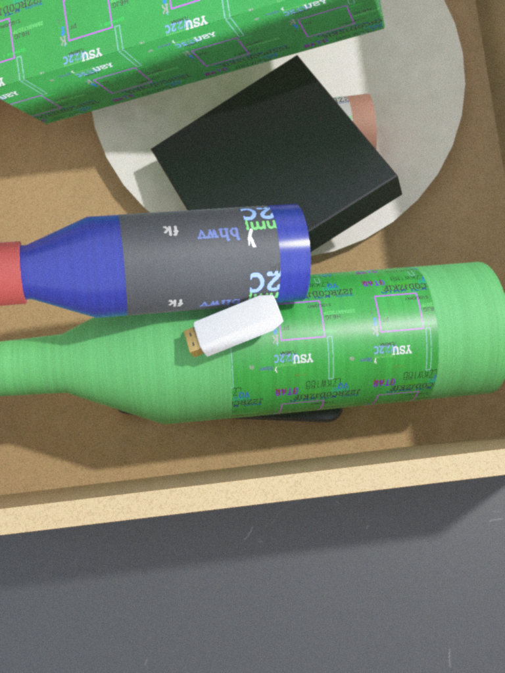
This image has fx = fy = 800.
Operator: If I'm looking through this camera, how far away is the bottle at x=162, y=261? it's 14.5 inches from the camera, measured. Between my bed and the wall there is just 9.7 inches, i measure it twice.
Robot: 14.5 inches.
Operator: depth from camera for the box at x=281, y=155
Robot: 18.8 inches.
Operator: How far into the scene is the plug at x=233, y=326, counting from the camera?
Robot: 15 inches.
